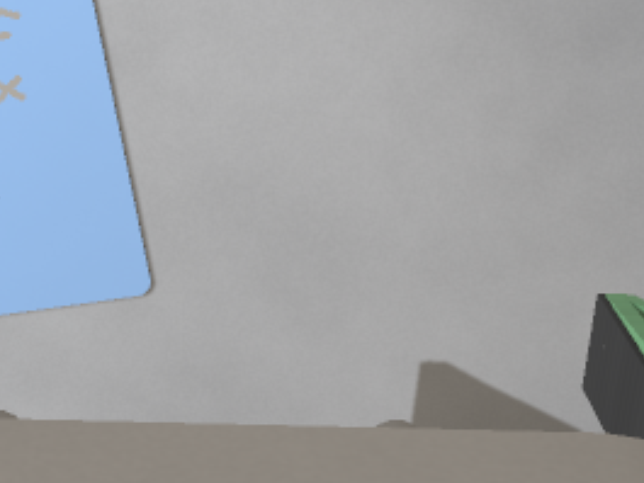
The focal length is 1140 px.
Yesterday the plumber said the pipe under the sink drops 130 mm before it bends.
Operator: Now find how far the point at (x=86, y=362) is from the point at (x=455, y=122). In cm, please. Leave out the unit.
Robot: 9.1
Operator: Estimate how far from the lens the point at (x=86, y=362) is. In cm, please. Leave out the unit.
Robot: 23.7
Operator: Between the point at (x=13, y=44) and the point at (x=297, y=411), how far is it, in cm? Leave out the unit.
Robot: 9.7
